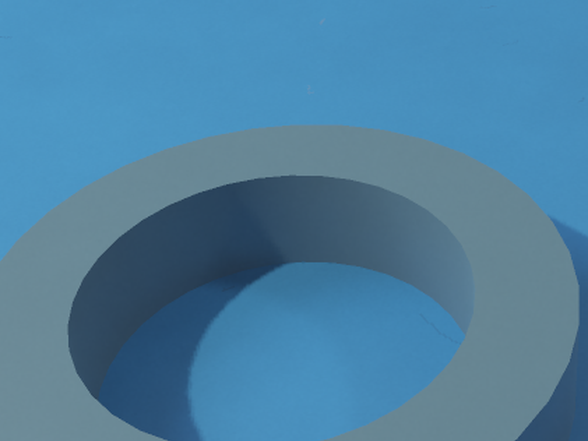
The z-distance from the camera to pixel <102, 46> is 361 mm.
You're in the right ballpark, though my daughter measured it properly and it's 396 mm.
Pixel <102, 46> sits 396 mm from the camera.
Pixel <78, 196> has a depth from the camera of 288 mm.
